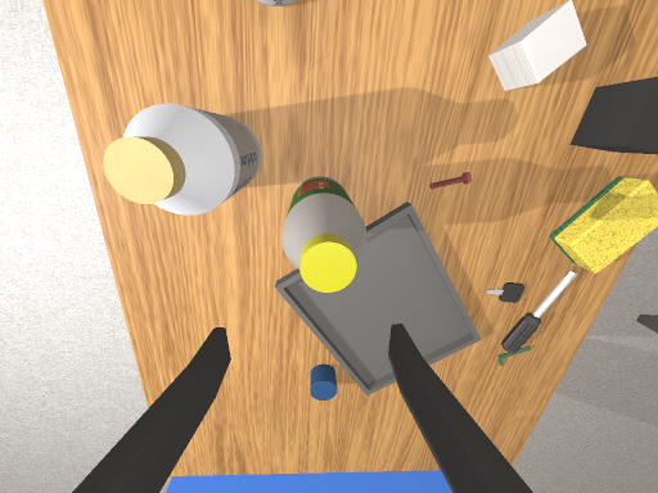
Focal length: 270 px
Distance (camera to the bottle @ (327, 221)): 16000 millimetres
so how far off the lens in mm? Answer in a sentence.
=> That 16000 millimetres doesn't fit this picture. I'd estimate 156 millimetres.
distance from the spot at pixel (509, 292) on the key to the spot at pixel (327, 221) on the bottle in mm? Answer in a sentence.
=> That's roughly 281 millimetres.
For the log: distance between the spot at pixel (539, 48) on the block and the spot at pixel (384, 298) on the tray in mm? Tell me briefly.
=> Straight line: 253 millimetres.
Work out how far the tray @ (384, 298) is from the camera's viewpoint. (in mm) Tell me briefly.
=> 312 millimetres from the camera.
